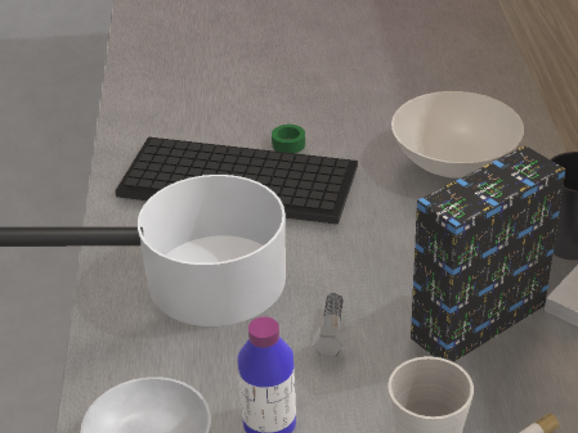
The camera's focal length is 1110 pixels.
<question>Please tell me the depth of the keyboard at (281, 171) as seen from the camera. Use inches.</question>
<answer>58.6 inches</answer>
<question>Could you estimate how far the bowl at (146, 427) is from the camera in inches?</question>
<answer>45.6 inches</answer>
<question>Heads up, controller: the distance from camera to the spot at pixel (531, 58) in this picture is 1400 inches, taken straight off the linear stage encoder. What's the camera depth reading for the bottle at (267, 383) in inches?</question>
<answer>42.8 inches</answer>
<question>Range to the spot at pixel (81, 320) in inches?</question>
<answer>51 inches</answer>
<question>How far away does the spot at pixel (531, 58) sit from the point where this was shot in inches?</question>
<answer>I think there's been a mix-up: it looks like 91.5 inches, not 1400 inches.</answer>
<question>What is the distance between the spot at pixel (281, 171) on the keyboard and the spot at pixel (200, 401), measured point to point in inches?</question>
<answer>16.9 inches</answer>
